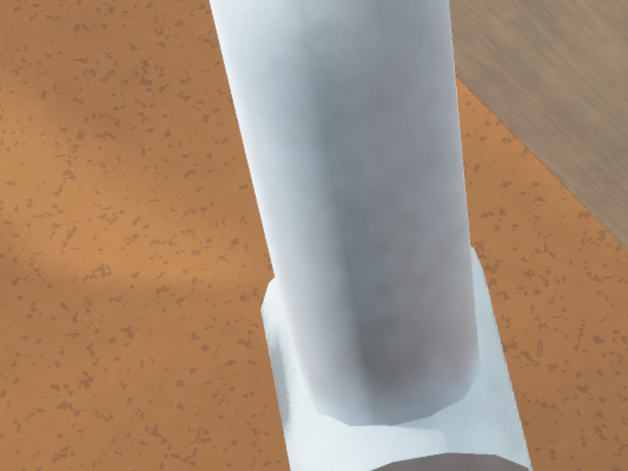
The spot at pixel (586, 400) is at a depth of 1.035 metres.
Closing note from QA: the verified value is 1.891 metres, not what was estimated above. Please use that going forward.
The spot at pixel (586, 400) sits 1.891 metres from the camera.
